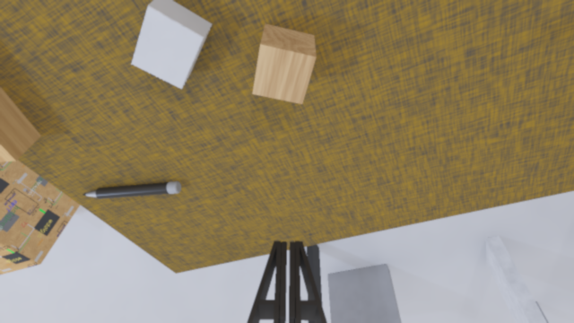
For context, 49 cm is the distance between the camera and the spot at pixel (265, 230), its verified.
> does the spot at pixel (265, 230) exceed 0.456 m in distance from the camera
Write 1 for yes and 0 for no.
1
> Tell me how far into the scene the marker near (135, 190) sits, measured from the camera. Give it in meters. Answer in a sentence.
The depth is 0.412 m.
